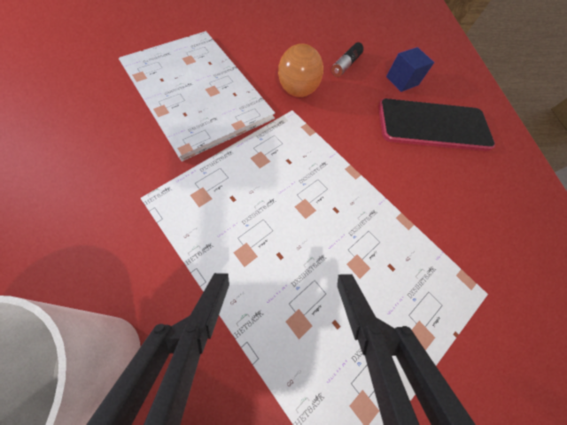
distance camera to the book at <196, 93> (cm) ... 28.2
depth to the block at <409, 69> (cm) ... 29.9
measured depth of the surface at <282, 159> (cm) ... 26.4
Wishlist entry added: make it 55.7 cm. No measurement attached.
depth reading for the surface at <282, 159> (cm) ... 26.4
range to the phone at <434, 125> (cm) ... 29.3
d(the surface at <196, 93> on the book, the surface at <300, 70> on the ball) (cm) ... 13.3
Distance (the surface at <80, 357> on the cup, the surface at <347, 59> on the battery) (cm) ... 40.4
